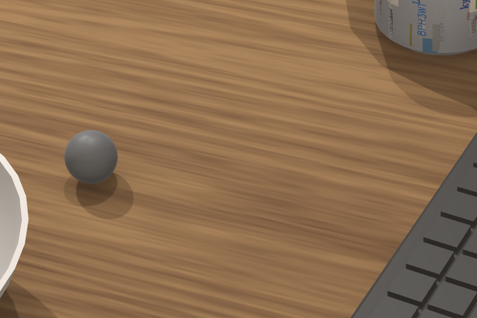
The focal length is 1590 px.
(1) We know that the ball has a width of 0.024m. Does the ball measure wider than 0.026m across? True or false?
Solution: false
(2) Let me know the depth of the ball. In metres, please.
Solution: 0.722
